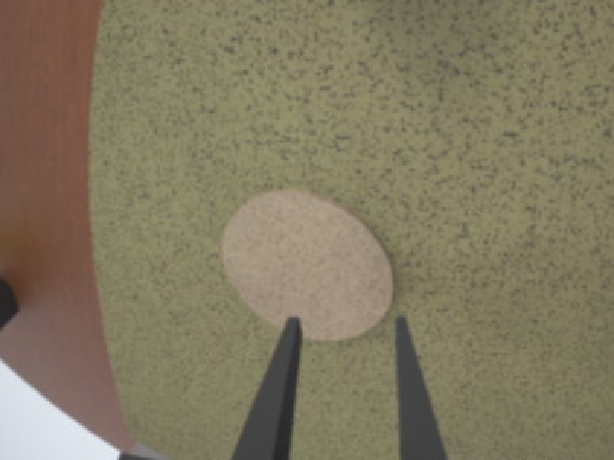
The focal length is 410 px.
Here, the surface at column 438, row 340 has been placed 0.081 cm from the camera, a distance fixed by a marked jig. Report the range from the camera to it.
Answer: 0.081 cm can't be right. It looks like about 20.6 cm.
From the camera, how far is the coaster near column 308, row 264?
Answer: Somewhere near 20.2 cm.
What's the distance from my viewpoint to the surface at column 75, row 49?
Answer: Close to 130.4 cm.
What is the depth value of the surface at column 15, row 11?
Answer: 131.6 cm.
